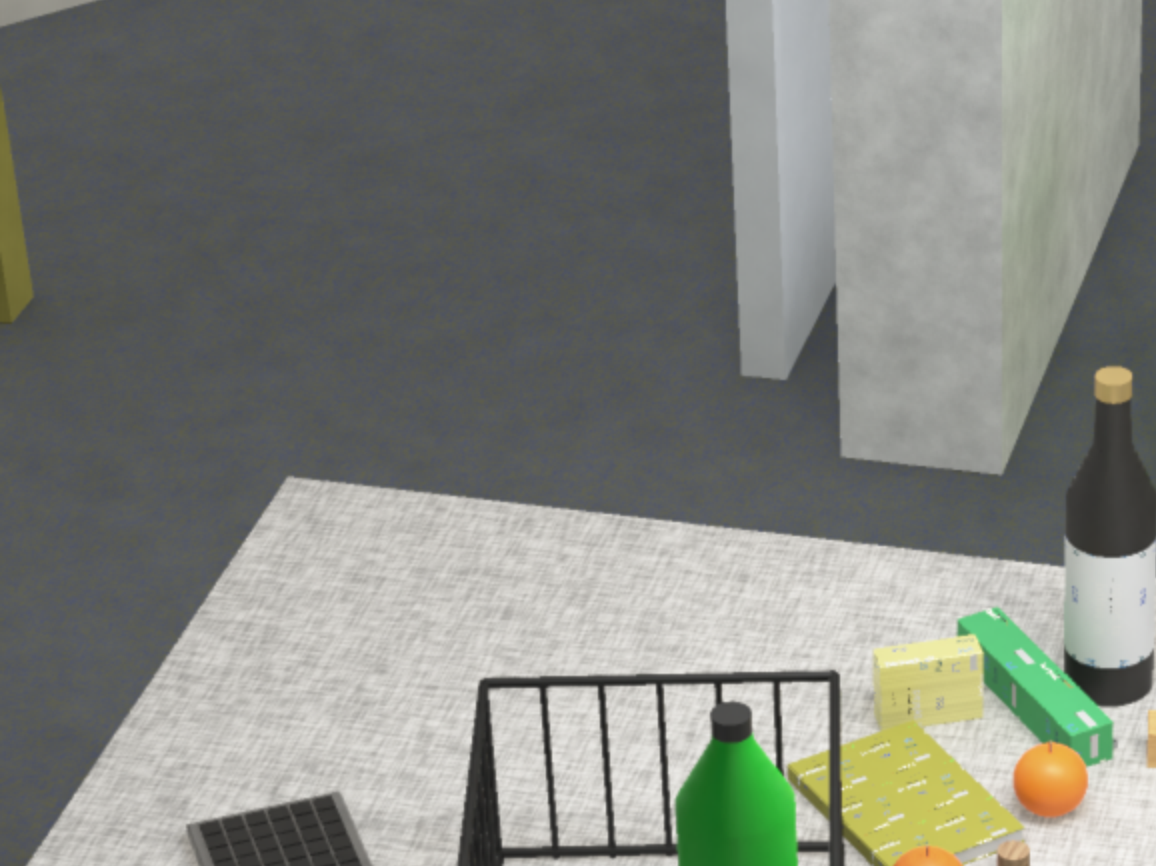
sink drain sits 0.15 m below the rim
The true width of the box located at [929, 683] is 0.09 m.
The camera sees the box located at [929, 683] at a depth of 3.5 m.
